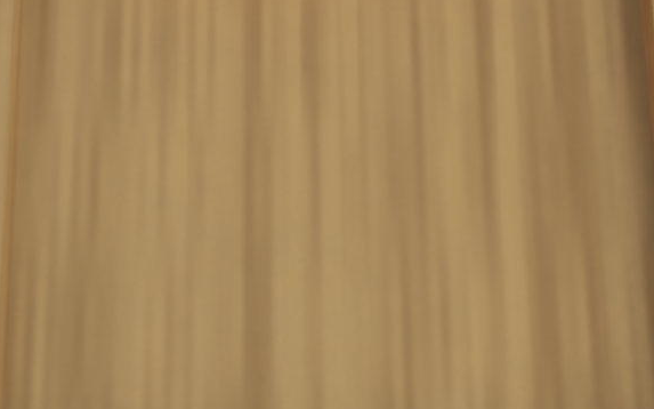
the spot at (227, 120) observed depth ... 31 cm.
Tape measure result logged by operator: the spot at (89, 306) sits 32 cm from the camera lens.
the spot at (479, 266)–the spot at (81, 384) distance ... 6 cm.
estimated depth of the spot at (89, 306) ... 32 cm.
